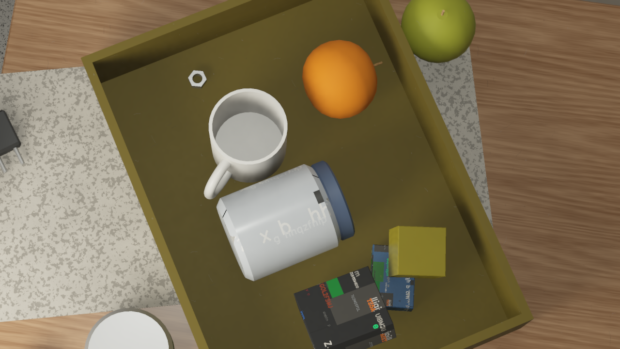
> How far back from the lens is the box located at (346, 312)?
~1.39 m
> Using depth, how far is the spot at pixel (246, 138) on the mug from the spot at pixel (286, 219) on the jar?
~0.13 m
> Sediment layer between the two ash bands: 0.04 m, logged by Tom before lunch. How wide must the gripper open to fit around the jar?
~0.12 m
